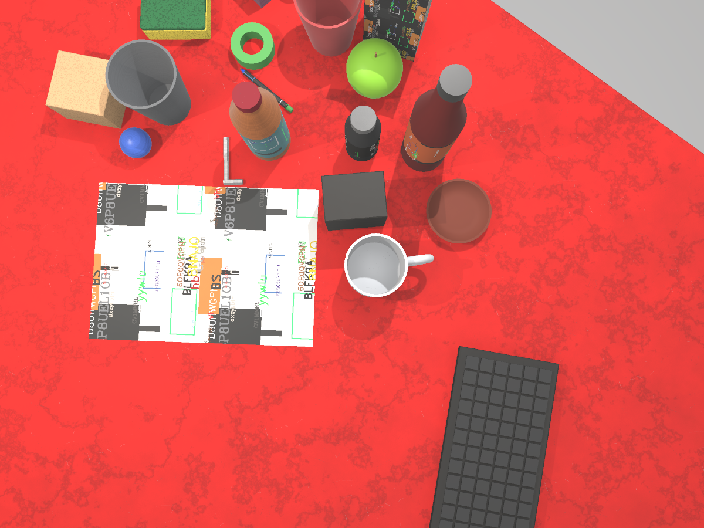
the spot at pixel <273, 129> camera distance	24.3 inches.
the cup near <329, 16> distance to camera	28.7 inches.
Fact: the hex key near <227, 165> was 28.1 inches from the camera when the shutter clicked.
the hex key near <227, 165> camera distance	28.1 inches.
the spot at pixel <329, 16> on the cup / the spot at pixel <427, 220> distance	12.4 inches.
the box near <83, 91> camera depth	26.6 inches.
